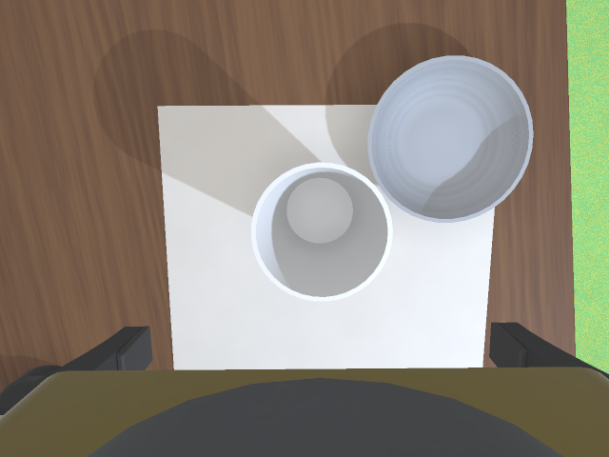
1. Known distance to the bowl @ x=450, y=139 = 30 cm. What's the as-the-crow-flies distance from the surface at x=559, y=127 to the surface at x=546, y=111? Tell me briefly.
As the crow flies, the surface at x=559, y=127 to the surface at x=546, y=111 is 1.4 cm.
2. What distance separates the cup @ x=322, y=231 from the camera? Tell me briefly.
The range from the camera to the cup @ x=322, y=231 is 31.4 cm.
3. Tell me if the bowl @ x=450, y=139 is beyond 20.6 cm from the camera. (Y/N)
Y
